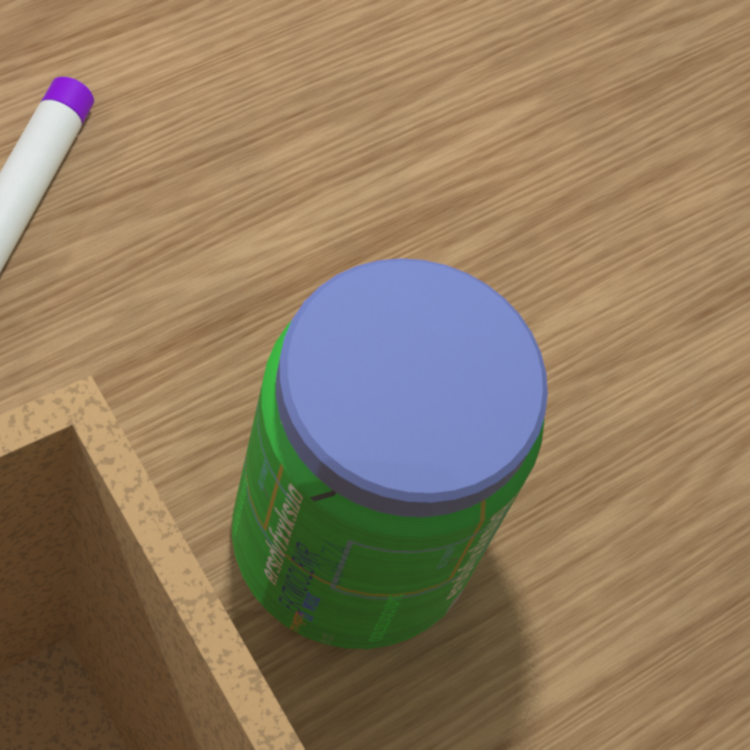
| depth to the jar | 511 mm. |
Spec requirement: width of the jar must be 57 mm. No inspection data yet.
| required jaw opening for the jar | 82 mm. |
